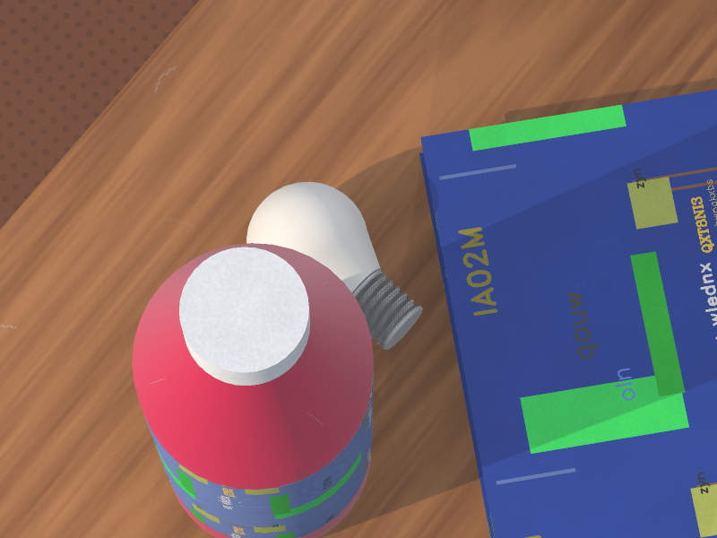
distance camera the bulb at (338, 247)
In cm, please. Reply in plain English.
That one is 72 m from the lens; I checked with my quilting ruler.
72 m can't be right. It looks like about 72 cm.
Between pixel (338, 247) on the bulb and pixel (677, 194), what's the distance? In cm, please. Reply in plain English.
roughly 10.2 cm
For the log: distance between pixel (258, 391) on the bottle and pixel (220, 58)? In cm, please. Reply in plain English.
My estimate is 19.3 cm.
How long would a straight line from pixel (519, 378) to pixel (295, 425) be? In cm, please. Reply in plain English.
It comes to 12.8 cm.
